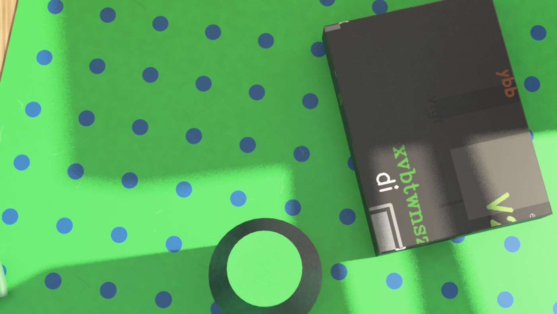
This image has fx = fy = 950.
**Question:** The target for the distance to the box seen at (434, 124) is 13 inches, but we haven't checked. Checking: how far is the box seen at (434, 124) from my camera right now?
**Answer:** Approximately 20.7 inches.

